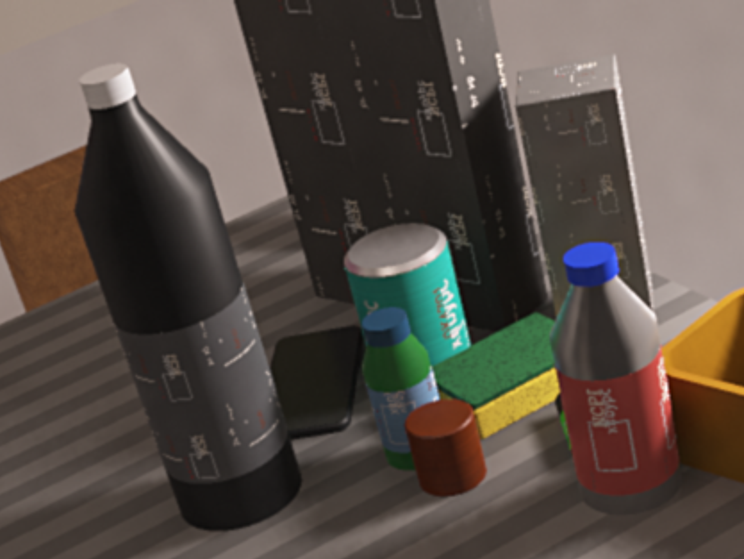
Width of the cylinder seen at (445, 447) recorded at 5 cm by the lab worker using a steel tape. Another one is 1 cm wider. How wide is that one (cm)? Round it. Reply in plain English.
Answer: That comes to 6 cm.
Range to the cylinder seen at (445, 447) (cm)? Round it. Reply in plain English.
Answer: It's 122 cm away.
